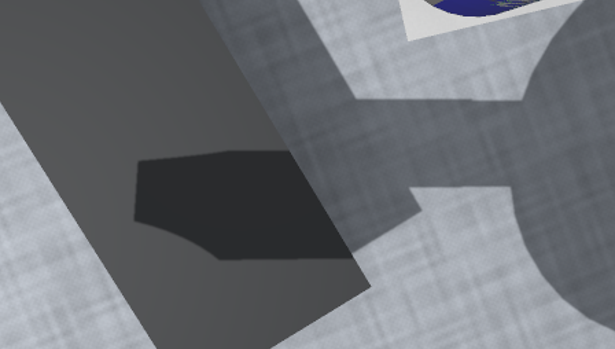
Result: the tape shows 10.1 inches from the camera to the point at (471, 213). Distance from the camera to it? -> It's 10.1 inches, as stated.
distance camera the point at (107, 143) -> The depth is 7 inches.
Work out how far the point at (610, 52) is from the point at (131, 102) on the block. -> 7 inches
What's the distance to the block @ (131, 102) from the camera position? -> That's 7 inches.
